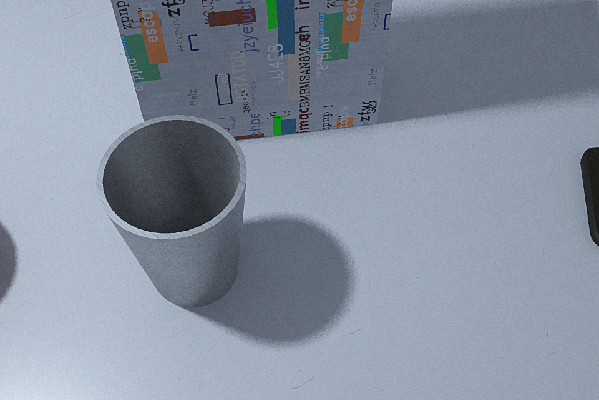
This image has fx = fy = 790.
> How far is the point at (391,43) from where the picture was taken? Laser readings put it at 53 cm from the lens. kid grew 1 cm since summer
53 cm, going by the figure you gave.
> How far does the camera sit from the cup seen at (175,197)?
Depth: 42.1 cm.
